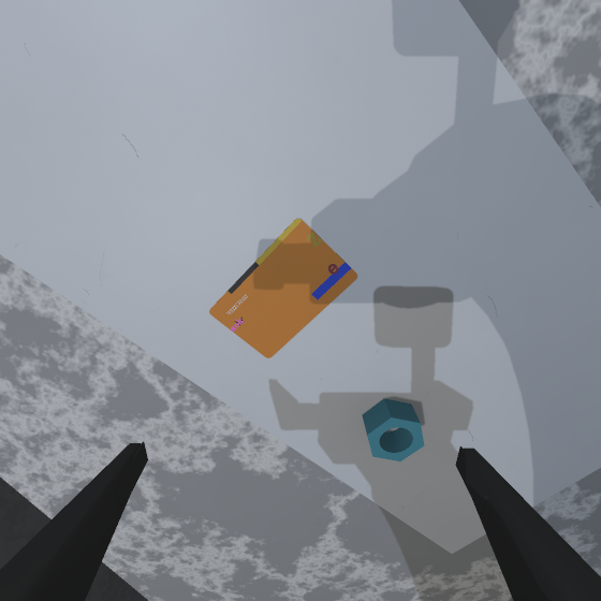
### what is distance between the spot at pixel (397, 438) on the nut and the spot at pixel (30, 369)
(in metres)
0.273 metres.

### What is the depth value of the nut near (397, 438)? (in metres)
0.261 metres.

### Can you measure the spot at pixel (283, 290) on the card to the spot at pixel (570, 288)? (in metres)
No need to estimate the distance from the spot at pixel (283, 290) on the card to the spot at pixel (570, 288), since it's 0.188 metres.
0.188 metres.

